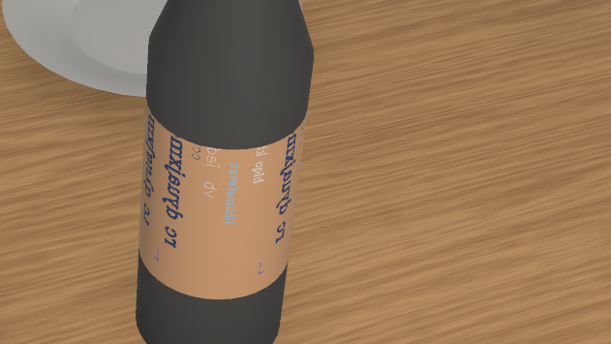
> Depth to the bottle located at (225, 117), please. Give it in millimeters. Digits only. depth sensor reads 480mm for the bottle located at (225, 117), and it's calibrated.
480
